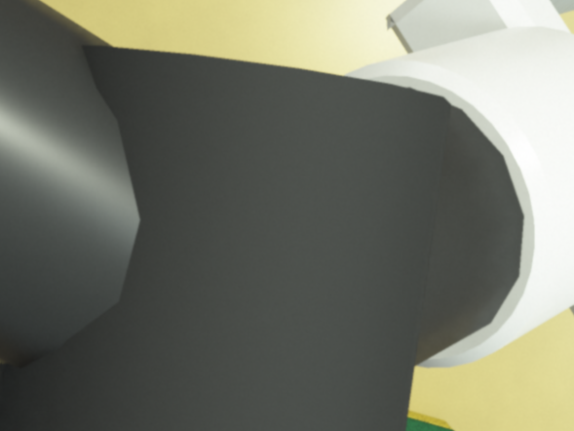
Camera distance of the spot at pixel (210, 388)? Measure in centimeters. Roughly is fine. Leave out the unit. 25
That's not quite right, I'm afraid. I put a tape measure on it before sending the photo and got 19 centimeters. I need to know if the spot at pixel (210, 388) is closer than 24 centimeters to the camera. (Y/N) Y
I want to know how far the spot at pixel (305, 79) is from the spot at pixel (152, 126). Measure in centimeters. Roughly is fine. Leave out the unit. 2
